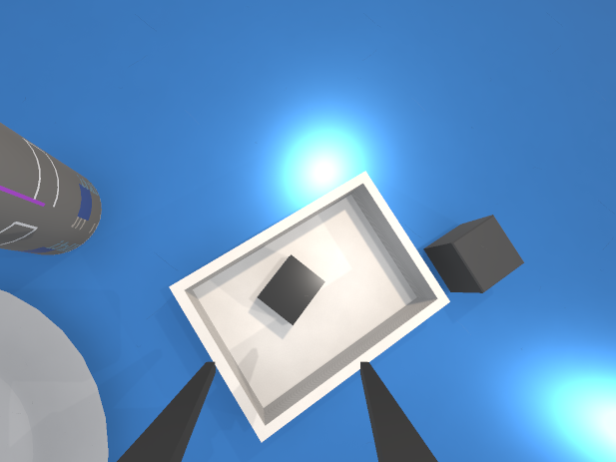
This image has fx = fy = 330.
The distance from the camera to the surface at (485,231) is 258 millimetres.
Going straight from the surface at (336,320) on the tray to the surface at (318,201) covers 98 millimetres.
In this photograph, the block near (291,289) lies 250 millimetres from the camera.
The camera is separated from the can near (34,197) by 178 millimetres.
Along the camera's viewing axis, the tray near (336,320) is 272 millimetres out.
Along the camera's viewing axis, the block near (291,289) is 250 millimetres out.
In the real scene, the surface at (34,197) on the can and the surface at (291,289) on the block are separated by 165 millimetres, point to point.
